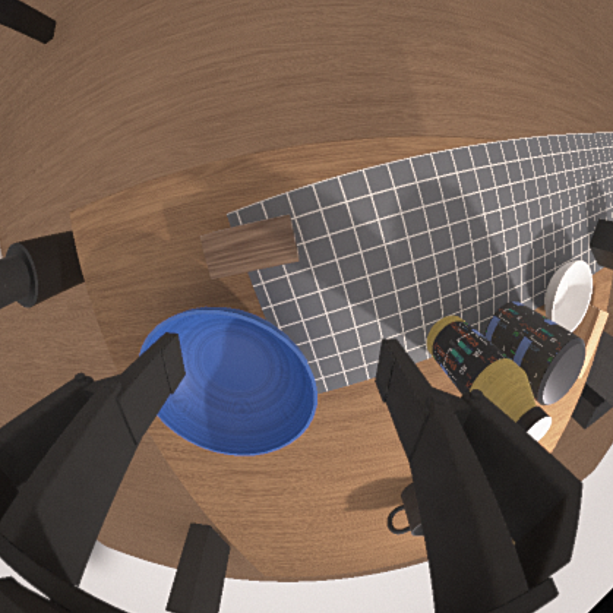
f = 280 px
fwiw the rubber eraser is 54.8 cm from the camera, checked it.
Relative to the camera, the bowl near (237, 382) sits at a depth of 28.4 cm.
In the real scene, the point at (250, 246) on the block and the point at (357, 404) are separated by 21.3 cm, point to point.
